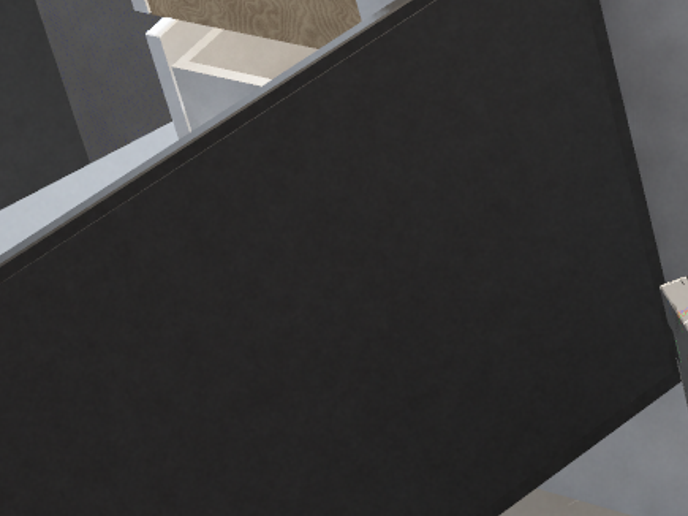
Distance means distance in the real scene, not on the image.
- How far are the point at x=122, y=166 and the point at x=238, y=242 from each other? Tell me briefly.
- Straight line: 0.83 m.
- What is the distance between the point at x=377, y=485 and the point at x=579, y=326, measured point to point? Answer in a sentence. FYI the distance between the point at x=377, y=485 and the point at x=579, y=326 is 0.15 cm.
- It looks closer to 0.15 m, so I'd double-check that 0.15 cm.
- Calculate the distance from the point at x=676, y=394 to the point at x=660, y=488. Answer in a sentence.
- It's about 0.09 m.
